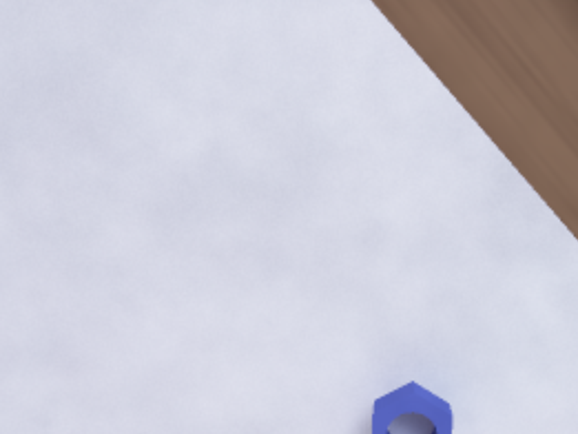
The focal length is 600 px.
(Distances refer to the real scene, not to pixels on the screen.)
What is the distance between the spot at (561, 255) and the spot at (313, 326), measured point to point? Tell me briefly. I'd say 8.4 centimeters.
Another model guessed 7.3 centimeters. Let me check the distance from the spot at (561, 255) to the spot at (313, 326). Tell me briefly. My estimate is 8.4 centimeters.
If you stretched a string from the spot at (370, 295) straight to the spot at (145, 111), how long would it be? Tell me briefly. 8.9 centimeters or so.
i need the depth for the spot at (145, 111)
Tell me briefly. 20.6 centimeters, roughly.
